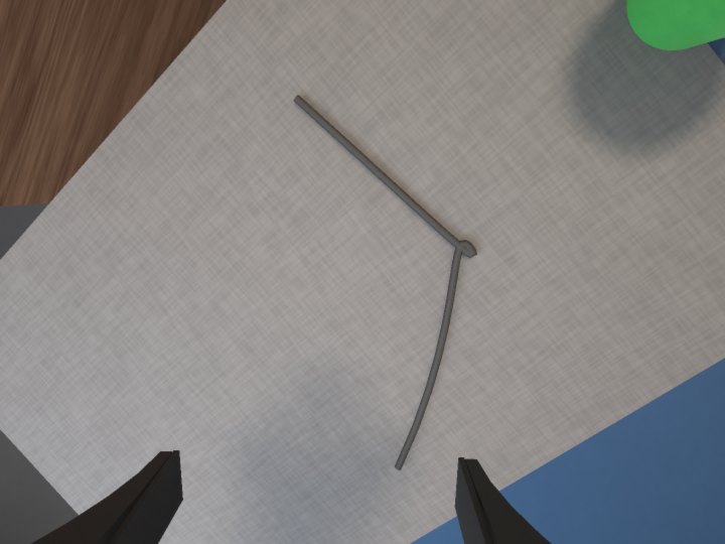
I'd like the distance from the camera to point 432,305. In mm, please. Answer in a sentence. Point 432,305 sits 328 millimetres from the camera.
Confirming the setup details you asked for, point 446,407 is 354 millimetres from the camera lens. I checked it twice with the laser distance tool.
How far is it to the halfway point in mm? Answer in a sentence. That comes to 177 millimetres.
